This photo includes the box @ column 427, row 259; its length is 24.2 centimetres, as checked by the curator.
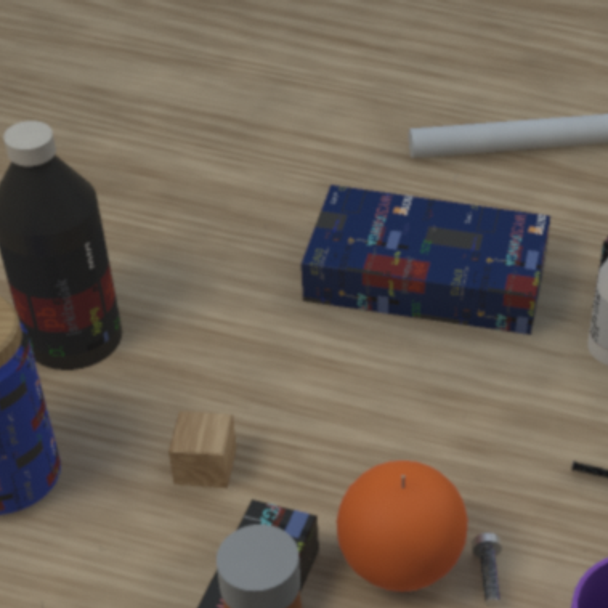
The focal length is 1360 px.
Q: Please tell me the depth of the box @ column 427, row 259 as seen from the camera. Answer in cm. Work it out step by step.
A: Physical span ≈ 24.2 cm (as stated)
Edge pixels: (310, 241), (540, 275)
Apparent span = √((540 − 310)² + (275 − 241)²) = 232 px
Distance = focal length × physical span / apparent span = 1360 × 24.2 / 232 = 141.9 cm
